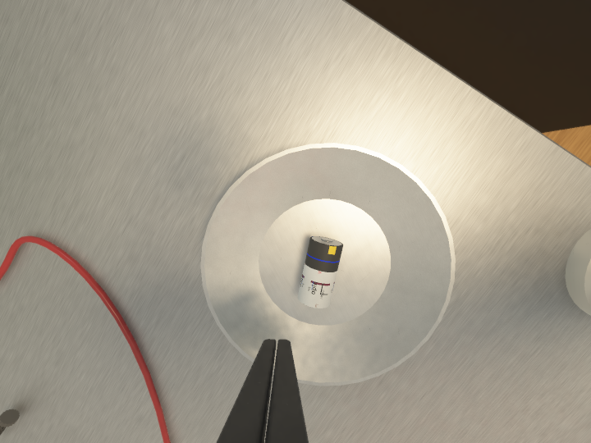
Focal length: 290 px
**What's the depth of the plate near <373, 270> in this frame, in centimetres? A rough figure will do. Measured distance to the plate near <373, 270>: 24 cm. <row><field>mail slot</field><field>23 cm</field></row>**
The depth is 24 cm.

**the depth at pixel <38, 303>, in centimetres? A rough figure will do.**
It's 26 cm away.

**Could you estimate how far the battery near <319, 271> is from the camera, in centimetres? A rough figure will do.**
That's 22 cm.

